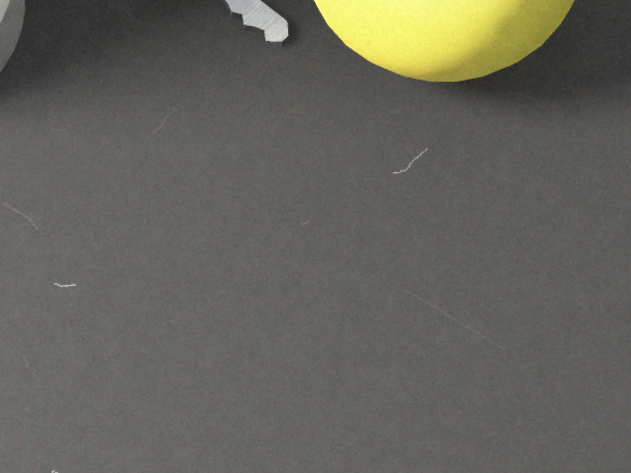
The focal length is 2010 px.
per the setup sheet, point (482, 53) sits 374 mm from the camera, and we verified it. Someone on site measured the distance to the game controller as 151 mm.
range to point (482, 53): 374 mm
